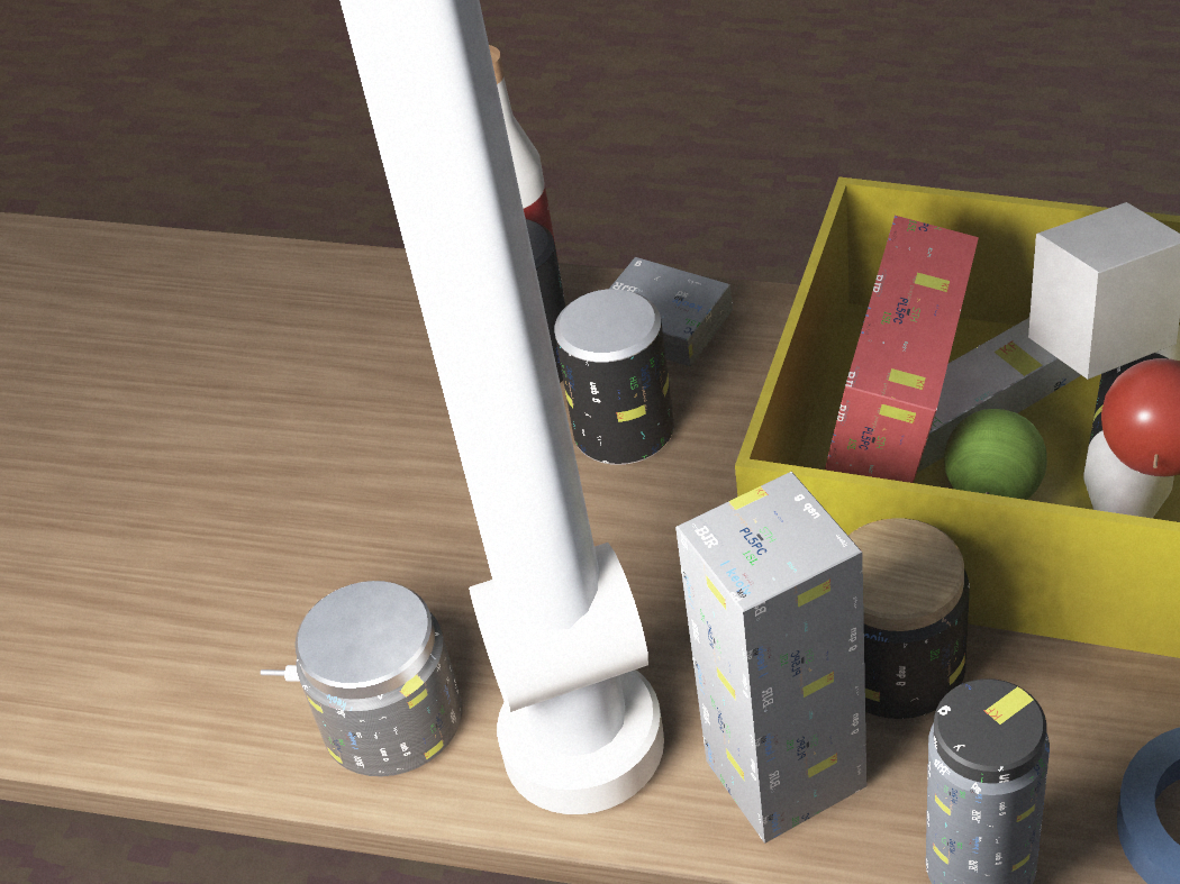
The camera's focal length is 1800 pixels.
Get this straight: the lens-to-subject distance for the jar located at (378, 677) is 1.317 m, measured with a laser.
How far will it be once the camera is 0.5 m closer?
0.817 m
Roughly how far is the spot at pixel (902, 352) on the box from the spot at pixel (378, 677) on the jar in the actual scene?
0.488 m
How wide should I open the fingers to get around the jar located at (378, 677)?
0.107 m
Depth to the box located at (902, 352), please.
1.465 m
